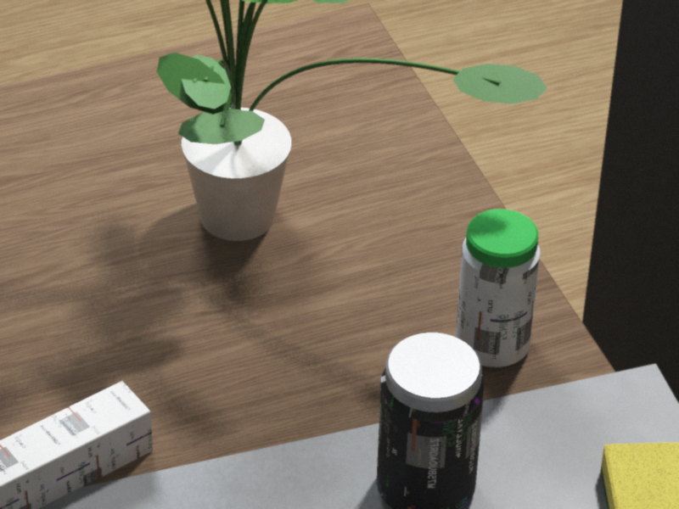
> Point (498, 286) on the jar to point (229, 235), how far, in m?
My estimate is 0.27 m.
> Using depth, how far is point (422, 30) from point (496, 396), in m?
That's roughly 1.49 m.
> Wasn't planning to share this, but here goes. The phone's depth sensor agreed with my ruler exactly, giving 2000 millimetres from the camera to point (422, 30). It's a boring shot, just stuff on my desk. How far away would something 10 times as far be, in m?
That comes to 20 m.
